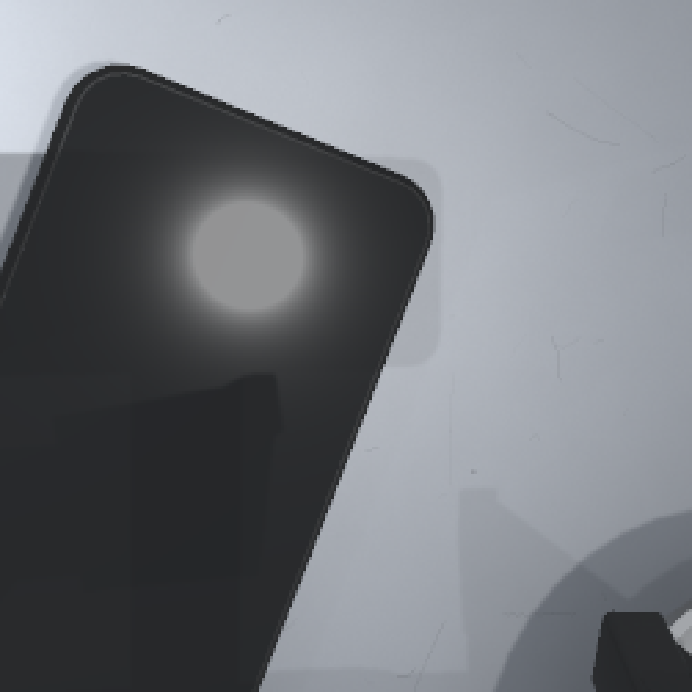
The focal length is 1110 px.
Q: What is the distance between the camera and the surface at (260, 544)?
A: ~0.219 metres
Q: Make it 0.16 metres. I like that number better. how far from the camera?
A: ~0.219 metres
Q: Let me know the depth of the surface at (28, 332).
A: ~0.197 metres
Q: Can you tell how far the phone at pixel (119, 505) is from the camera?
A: ~0.208 metres
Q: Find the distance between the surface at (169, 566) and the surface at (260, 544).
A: ~0.018 metres
